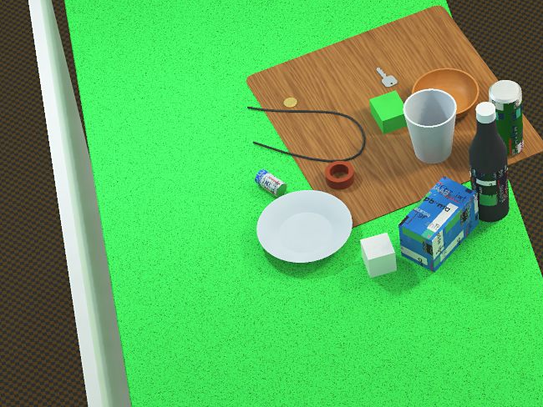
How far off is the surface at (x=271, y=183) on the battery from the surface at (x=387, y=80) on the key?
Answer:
about 0.31 m
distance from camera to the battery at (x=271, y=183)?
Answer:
about 3.57 m
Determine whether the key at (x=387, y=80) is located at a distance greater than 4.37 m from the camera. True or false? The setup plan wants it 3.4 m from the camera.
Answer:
false
